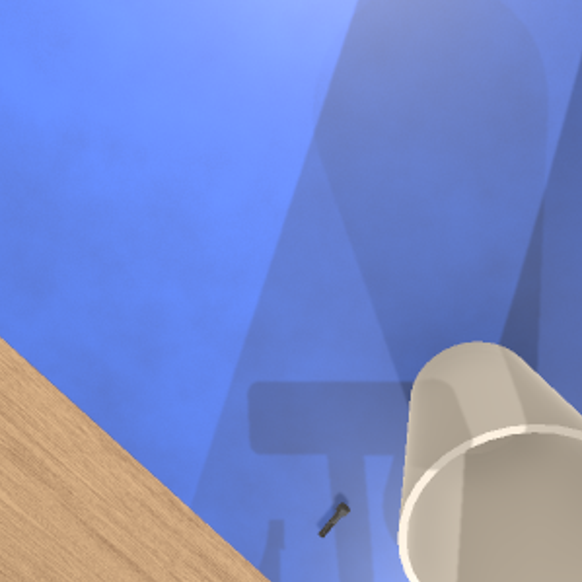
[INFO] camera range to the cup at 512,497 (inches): 12.4
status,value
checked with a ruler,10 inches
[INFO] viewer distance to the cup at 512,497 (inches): 10
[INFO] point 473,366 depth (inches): 9.5
